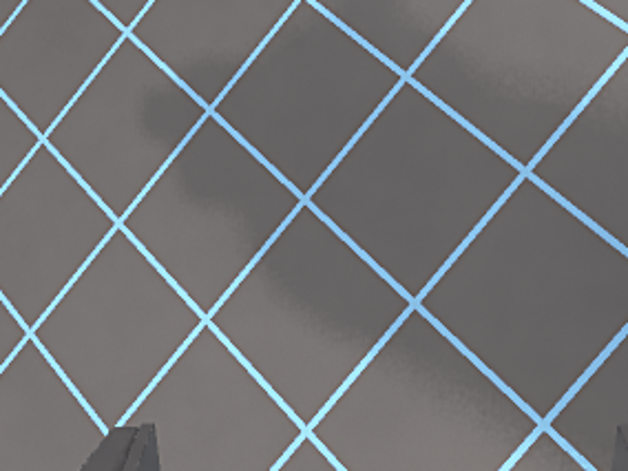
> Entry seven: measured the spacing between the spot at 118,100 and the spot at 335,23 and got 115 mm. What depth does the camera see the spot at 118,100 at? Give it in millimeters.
About 422 mm
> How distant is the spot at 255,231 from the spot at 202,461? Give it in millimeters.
About 98 mm
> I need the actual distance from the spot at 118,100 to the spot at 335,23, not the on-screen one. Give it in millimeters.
115 mm
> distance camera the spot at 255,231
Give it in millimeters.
About 376 mm
